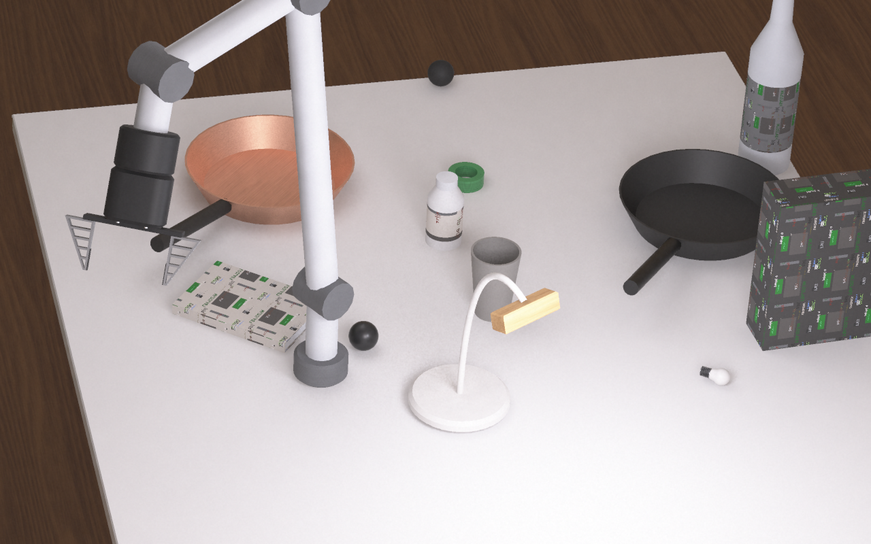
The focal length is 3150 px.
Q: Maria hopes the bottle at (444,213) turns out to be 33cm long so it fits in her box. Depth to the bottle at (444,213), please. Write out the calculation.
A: Physical size ≈ 11.3 cm
Endpoints: (443, 250), (447, 171)
Size in pixels = √((447 − 443)² + (250 − 171)²) = 79 px
Distance = focal length × physical size ÷ size in pixels = 3150 × 11.3 ÷ 79 = 450.6 cm
